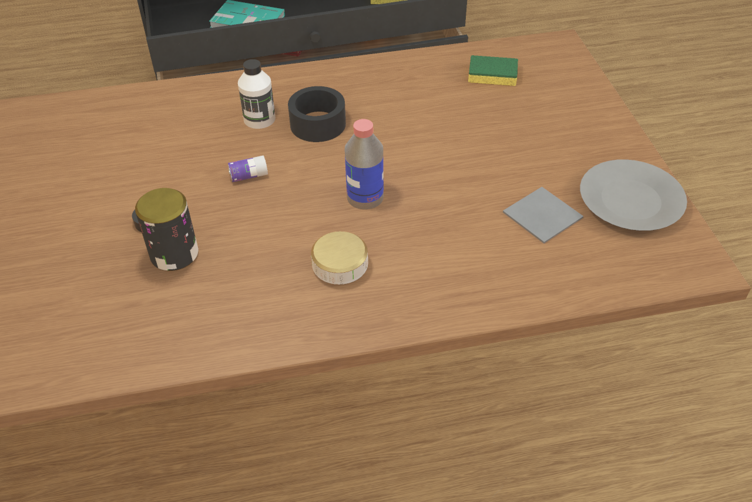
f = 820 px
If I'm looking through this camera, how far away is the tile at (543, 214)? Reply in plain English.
The camera is separated from the tile at (543, 214) by 1312 millimetres.
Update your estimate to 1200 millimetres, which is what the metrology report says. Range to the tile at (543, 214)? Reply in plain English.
Along the camera's viewing axis, the tile at (543, 214) is 1200 millimetres out.
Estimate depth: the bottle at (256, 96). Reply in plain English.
The camera is separated from the bottle at (256, 96) by 1304 millimetres.
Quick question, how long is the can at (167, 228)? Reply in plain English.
The span of the can at (167, 228) along its longest direction is 116 millimetres.
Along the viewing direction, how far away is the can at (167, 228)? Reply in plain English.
The distance from the camera to the can at (167, 228) is 1074 millimetres.
